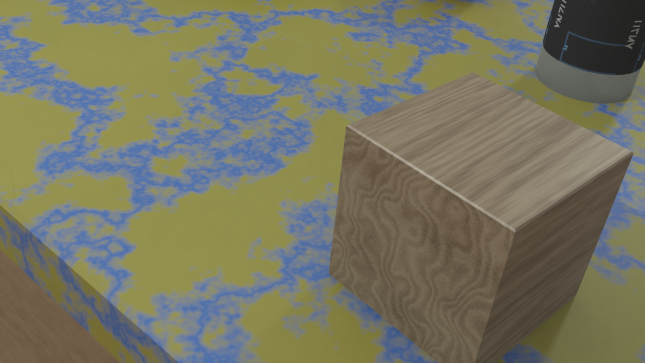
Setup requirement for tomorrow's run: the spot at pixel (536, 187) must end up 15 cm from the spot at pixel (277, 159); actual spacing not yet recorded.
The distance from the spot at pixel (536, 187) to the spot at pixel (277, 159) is 12 cm.
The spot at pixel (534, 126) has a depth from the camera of 20 cm.
